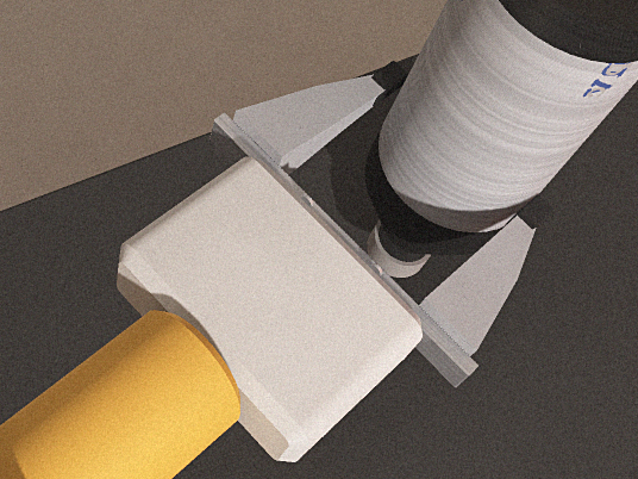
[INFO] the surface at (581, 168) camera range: 503 mm
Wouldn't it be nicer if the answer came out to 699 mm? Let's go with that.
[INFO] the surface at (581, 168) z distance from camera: 503 mm
